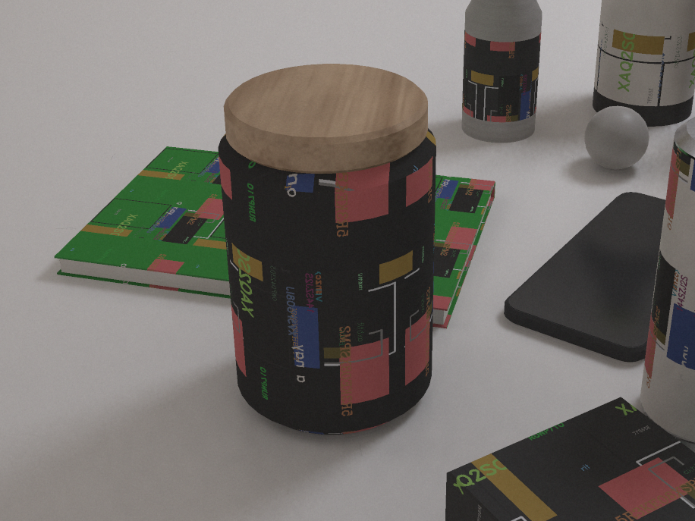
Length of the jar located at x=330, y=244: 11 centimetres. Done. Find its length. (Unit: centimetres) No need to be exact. 11 centimetres.
